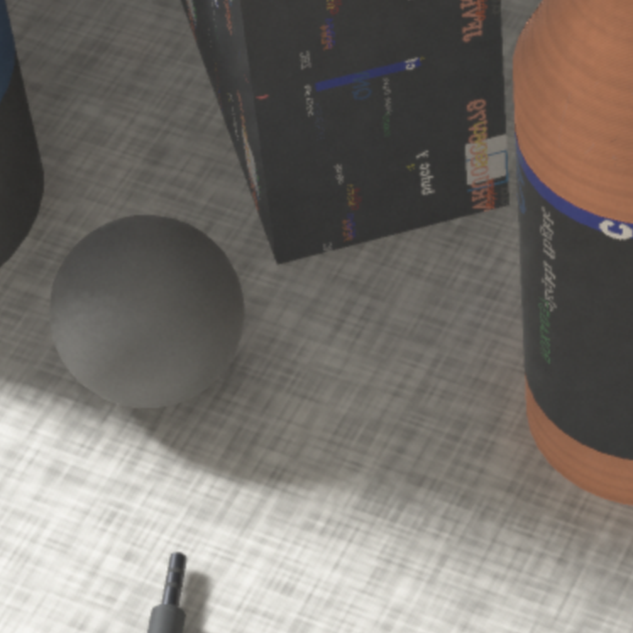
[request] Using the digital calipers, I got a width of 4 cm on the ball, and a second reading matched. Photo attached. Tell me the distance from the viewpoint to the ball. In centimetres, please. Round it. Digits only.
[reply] 56
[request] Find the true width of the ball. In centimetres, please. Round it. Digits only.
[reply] 4
